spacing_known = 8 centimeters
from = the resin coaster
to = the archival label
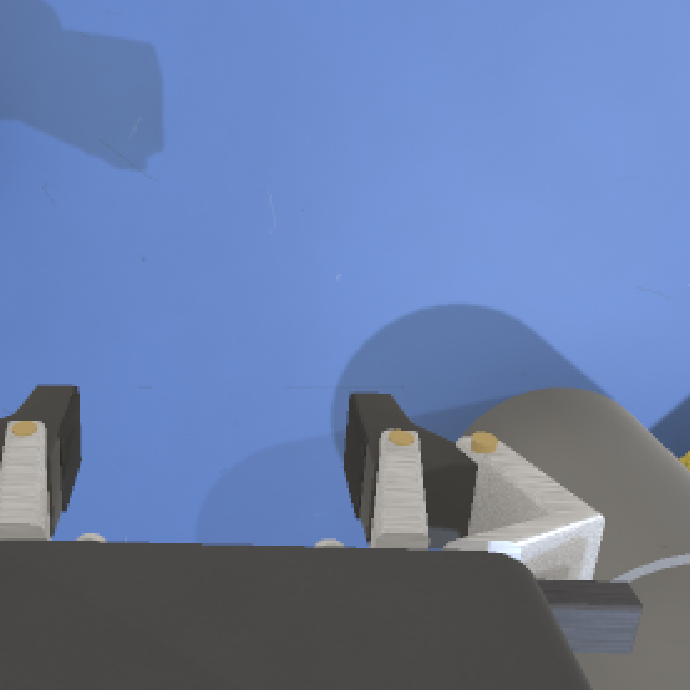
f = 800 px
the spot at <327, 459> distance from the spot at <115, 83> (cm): 15.4
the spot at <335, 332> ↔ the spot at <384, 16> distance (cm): 10.6
